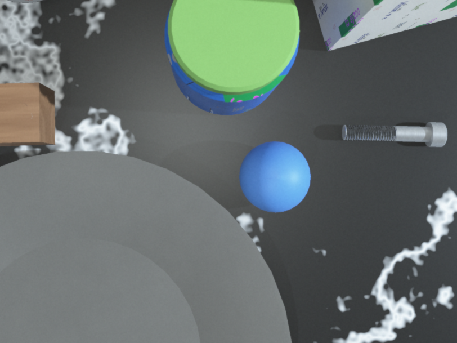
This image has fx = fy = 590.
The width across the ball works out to 0.041 m.
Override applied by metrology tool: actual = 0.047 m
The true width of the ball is 0.047 m.
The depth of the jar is 0.328 m.
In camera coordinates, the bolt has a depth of 0.42 m.
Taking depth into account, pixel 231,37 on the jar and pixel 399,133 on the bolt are 0.163 m apart.
